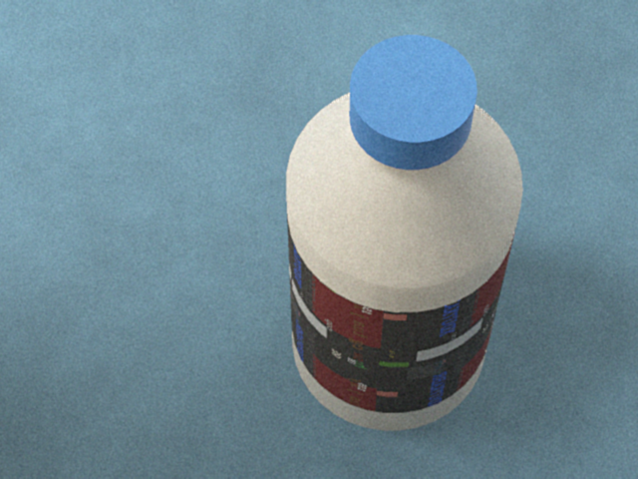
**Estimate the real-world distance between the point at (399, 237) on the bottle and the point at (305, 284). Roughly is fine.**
Somewhere around 2 inches.

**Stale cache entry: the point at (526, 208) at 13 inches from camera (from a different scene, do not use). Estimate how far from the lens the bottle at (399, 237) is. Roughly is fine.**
Its depth is about 15 inches.

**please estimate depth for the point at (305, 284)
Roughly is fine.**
That's 17 inches.

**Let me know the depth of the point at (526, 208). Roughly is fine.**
Somewhere near 20 inches.

